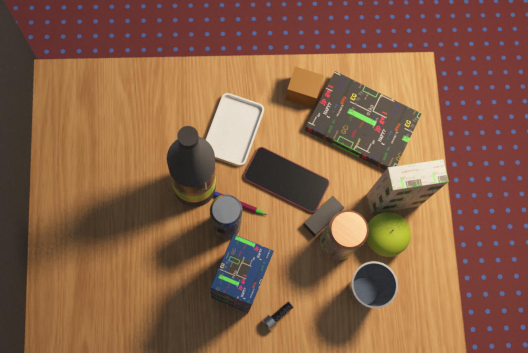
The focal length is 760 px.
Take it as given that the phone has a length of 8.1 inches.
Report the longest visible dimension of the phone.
8.1 inches

